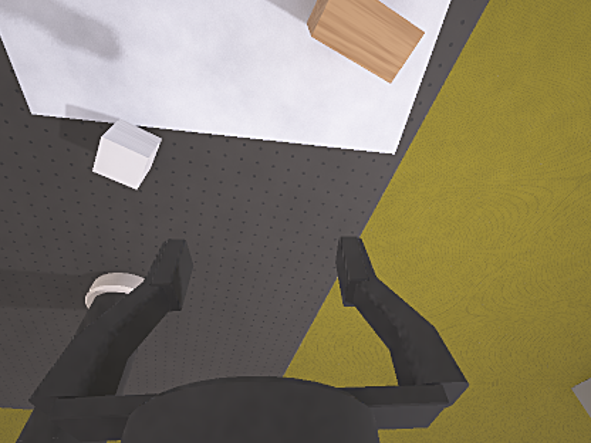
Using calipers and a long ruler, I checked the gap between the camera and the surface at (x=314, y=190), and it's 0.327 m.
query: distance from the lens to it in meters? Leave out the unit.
0.327

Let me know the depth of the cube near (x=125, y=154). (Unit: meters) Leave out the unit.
0.252

